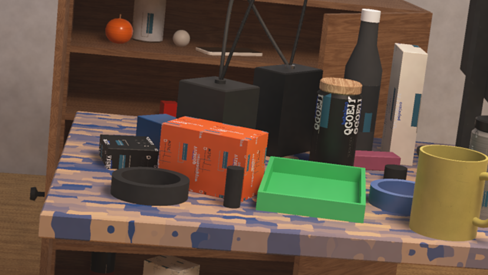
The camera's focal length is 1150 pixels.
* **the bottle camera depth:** 1.81 meters
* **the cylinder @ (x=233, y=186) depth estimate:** 1.45 meters
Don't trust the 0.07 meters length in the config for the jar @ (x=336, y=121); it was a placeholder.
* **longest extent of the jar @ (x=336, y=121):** 0.12 meters
